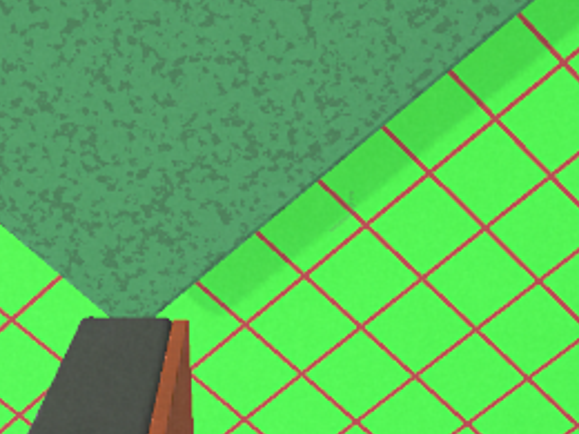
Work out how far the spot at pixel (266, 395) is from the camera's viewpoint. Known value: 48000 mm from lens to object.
I think there's been a mix-up: it looks like 239 mm, not 48000 mm.
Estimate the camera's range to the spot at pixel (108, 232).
197 mm
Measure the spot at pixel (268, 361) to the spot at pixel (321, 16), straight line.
76 mm
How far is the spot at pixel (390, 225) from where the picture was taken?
223 mm
